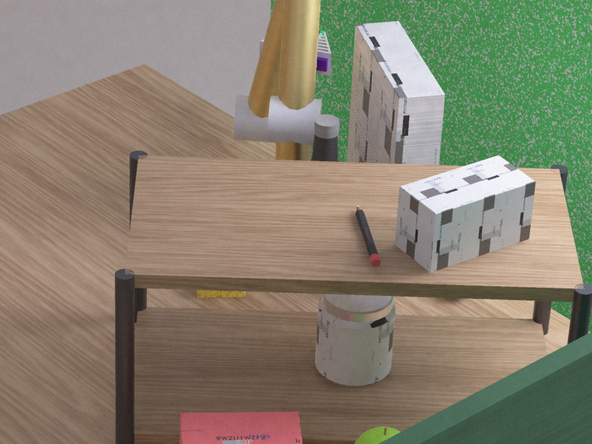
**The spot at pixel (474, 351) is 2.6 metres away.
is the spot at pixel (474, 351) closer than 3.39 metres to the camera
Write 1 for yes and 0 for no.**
1

